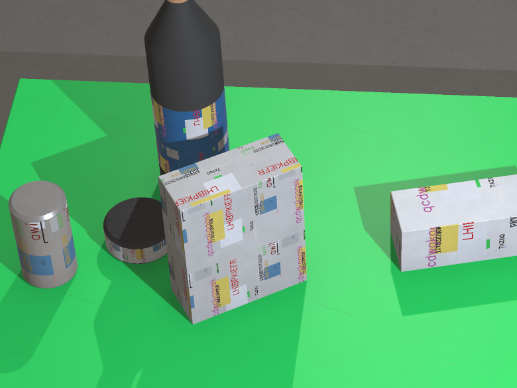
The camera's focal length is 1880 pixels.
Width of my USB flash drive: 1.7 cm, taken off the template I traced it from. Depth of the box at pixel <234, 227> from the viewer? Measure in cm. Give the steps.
Physical span ≈ 16.7 cm
Edges: (167, 253), (303, 204)
Apparent span = √((303 − 167)² + (253 − 204)²) = 145 px
Depth = focal length × physical span / apparent span = 1880 × 16.7 / 145 = 216.5 cm
